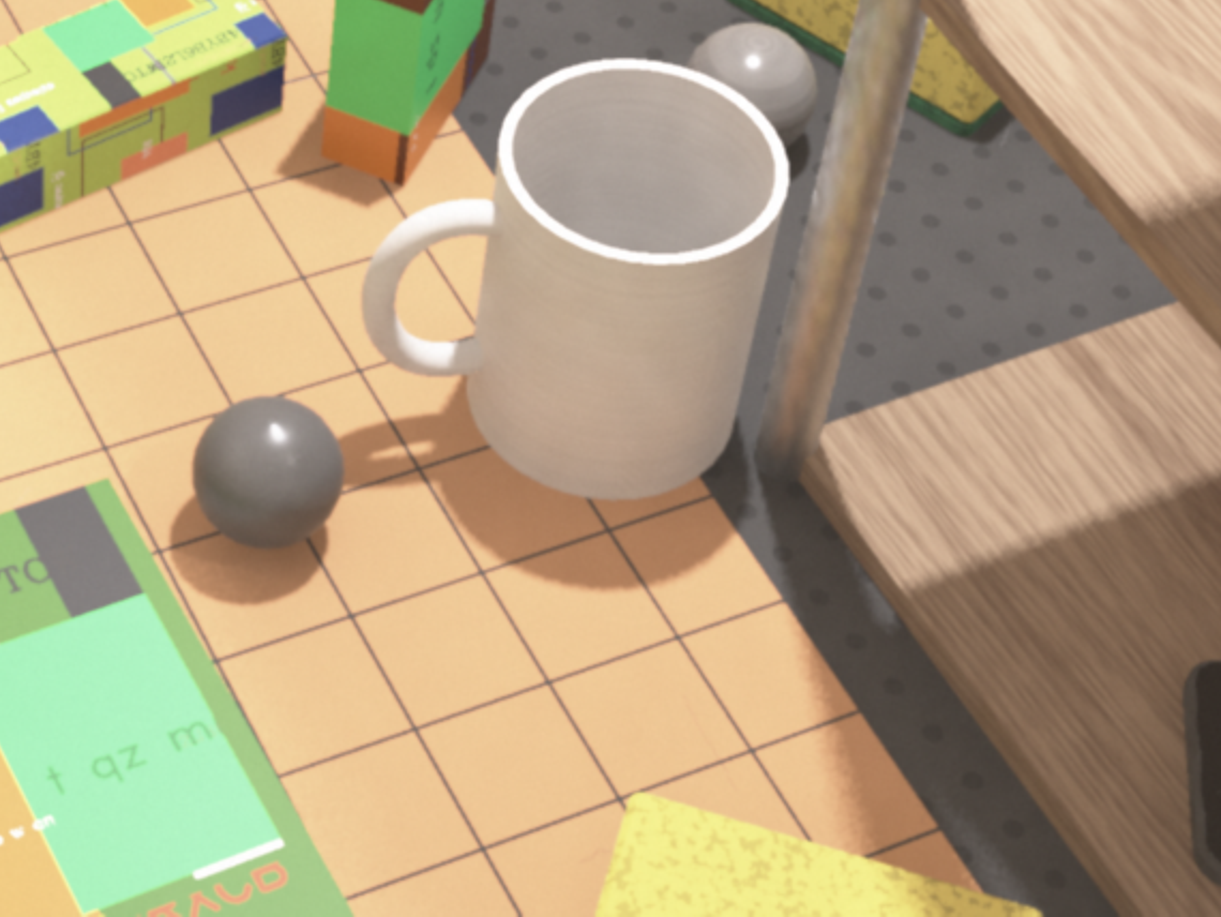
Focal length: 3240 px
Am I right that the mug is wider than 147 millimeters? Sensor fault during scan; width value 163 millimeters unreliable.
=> no
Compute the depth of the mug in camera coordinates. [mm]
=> 883 millimeters
